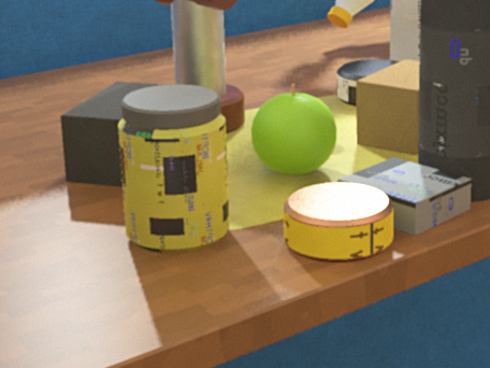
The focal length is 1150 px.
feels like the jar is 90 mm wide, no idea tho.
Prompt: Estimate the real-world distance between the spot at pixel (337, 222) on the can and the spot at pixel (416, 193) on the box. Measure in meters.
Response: 0.095 m

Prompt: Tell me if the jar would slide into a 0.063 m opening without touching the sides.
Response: no

